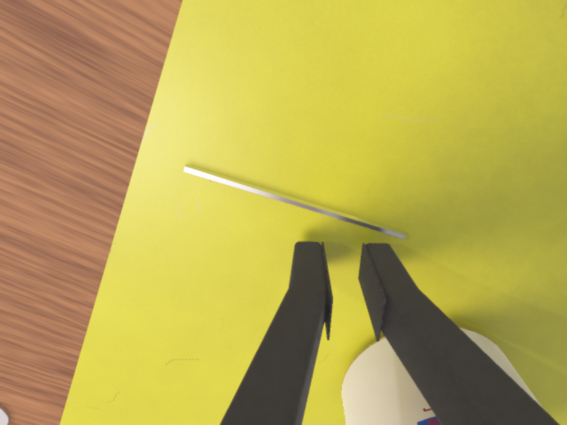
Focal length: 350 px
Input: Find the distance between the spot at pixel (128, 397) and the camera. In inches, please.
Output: 6.7
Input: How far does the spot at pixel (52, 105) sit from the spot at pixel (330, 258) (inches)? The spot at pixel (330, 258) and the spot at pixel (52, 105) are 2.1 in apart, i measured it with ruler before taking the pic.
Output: 2.1
